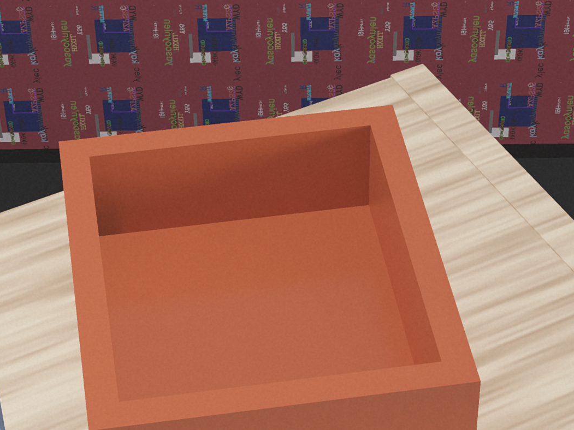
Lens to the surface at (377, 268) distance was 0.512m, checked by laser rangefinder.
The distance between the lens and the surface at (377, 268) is 0.512m.
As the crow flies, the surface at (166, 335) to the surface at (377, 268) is 0.063m.
